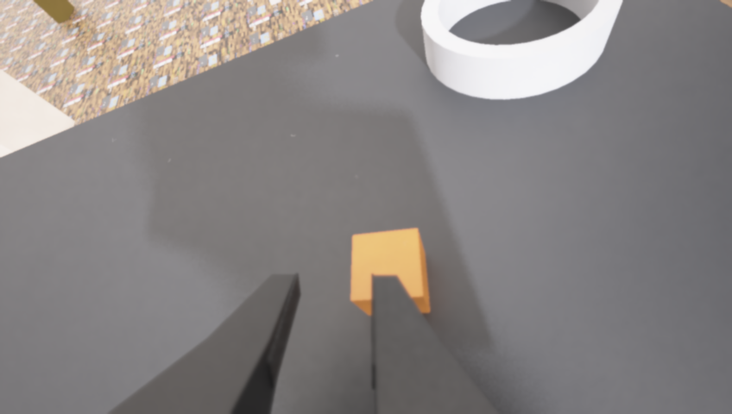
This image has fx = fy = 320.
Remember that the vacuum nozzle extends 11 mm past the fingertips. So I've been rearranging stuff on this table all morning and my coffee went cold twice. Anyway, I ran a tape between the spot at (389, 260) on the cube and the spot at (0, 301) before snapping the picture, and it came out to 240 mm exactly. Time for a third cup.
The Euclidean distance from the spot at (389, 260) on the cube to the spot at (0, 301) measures 240 mm.
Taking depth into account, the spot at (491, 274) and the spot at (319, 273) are 73 mm apart.
